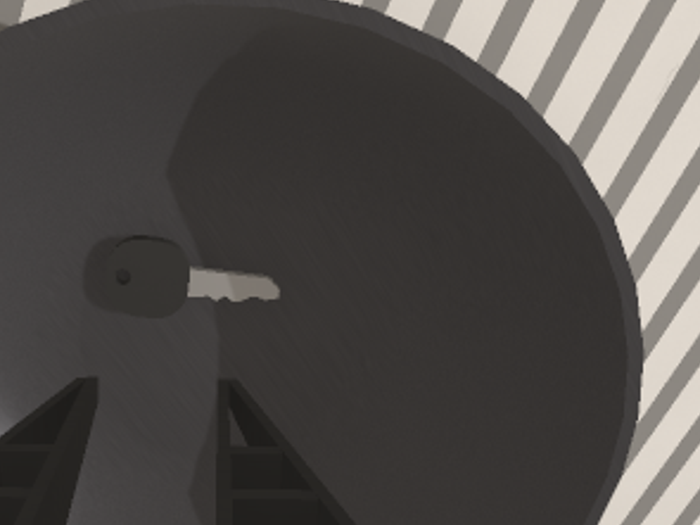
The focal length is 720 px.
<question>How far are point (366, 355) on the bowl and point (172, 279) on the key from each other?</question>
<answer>53 mm</answer>
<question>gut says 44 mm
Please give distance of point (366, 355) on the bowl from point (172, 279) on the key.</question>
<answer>53 mm</answer>
